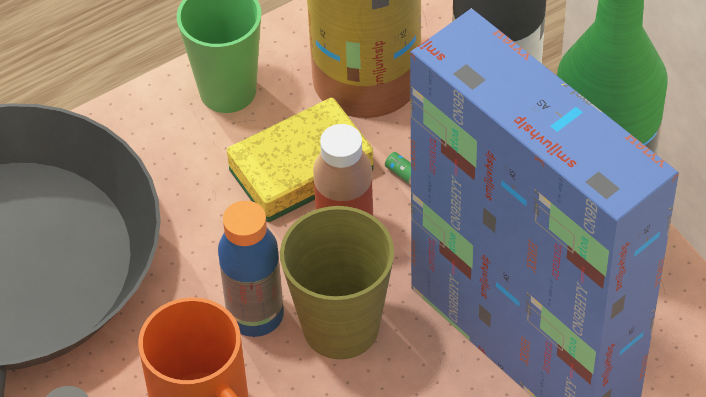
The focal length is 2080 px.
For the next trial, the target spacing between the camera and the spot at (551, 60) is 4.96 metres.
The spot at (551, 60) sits 2.85 metres from the camera.
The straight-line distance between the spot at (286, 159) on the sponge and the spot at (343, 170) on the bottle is 0.1 metres.
